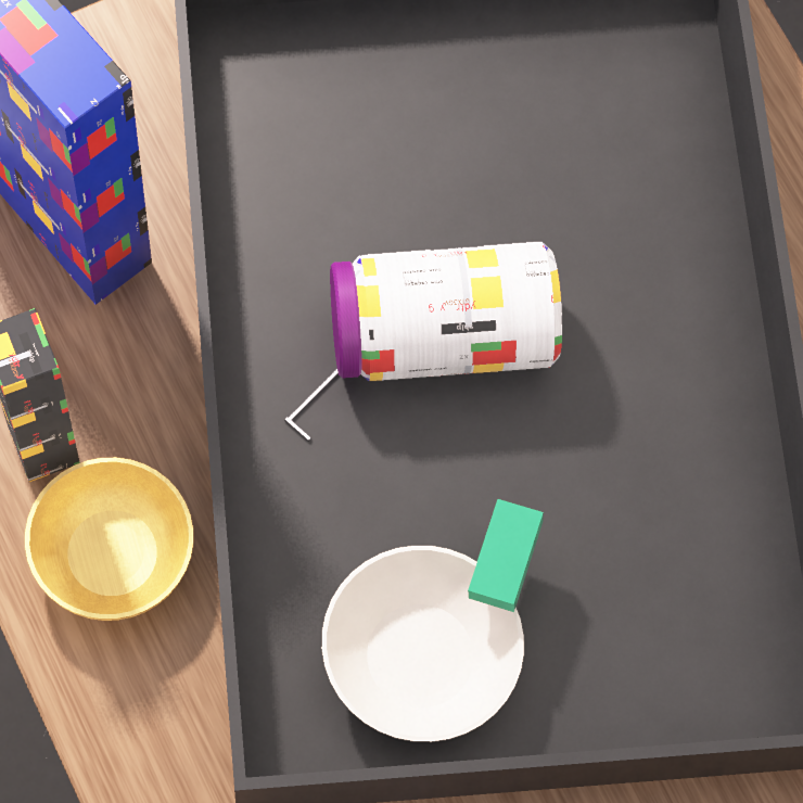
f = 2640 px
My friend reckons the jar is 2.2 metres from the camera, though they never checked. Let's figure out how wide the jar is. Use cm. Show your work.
Distance from the camera ≈ 178.2 cm
Edge pixels: (442, 250), (451, 374)
Span in the image = √((451 − 442)² + (374 − 250)²) = 124 px
True span = distance from the camera × span in the image ÷ focal length = 178.2 × 124 ÷ 2640 = 8.4 cm
